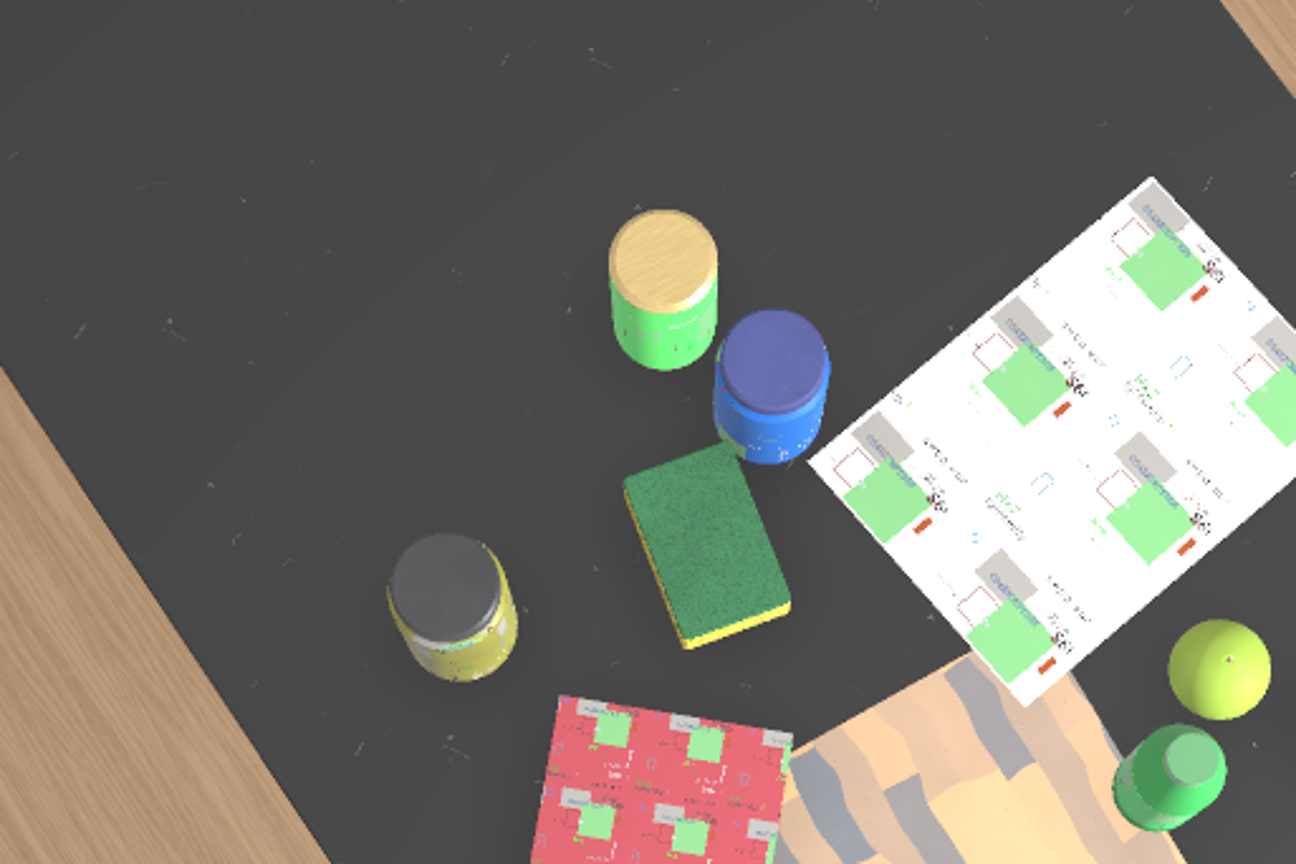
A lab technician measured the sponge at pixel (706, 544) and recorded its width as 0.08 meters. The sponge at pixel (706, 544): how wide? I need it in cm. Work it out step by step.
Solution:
Physical size = 8.0 cm (given)
So the width is 8.0 cm.
